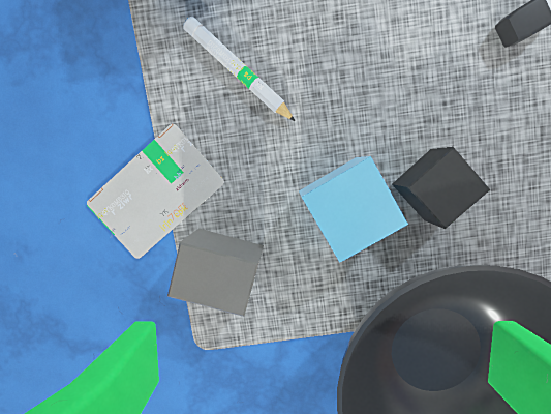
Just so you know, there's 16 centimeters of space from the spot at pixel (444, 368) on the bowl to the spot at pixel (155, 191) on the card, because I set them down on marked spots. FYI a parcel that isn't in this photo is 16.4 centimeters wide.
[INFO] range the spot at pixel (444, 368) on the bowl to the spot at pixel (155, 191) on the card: 16 centimeters
